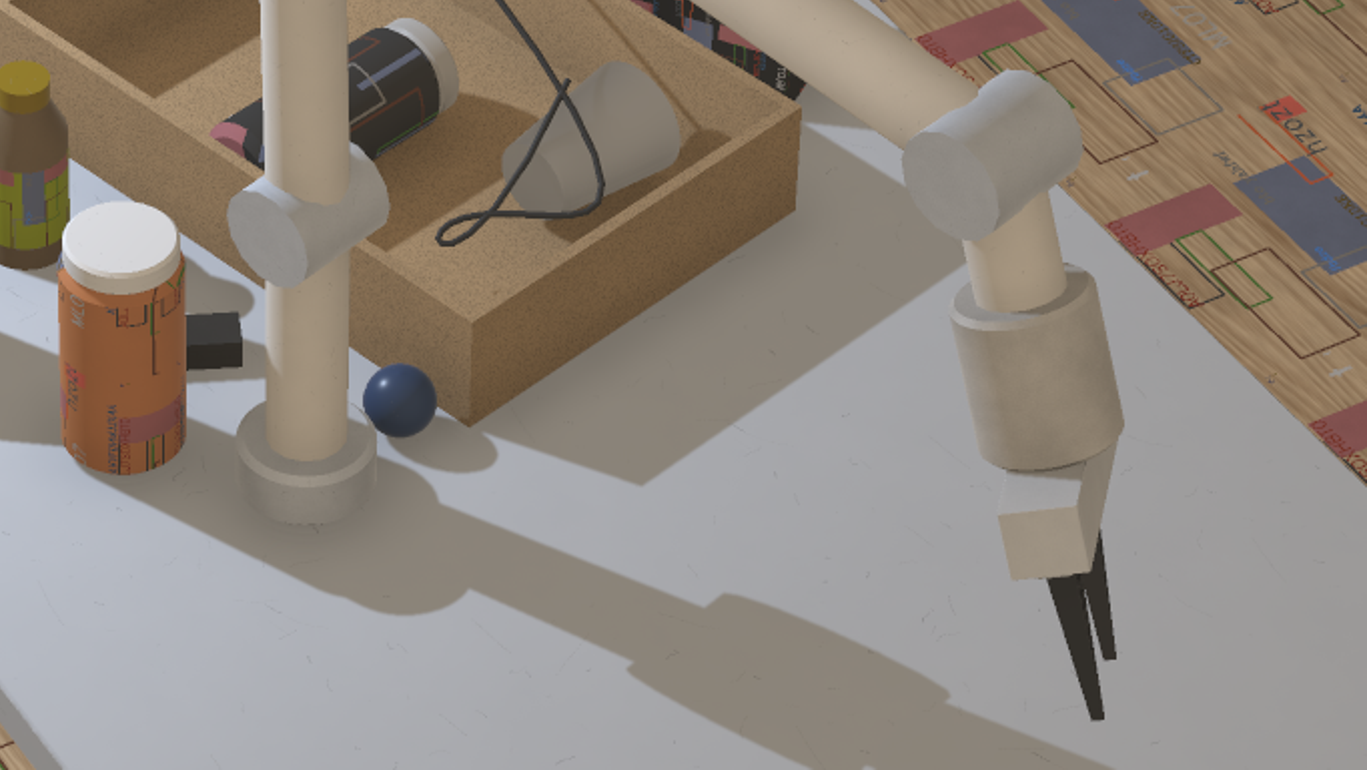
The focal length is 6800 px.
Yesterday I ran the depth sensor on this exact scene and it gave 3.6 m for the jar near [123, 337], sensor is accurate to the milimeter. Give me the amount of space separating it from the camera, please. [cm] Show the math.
Distance from the camera ≈ 360.0 cm, as given
No estimate is needed, so the answer is 360.0 cm.
